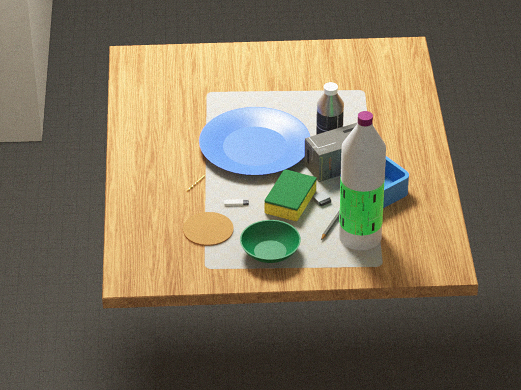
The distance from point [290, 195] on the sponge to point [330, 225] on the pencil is 0.11 m.
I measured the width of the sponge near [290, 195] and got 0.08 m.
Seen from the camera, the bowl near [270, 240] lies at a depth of 3.62 m.
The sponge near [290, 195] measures 0.08 m across.
